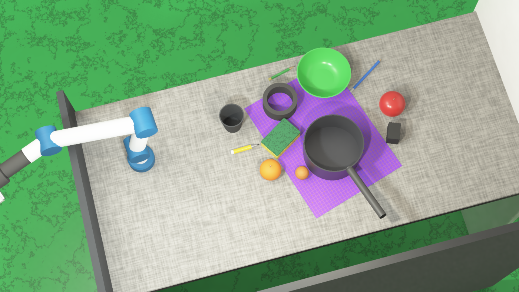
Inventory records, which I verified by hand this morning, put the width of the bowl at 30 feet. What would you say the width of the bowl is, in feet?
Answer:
30 feet can't be right. It looks like about 0.5 feet.
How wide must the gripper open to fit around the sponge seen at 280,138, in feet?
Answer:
0.2 feet
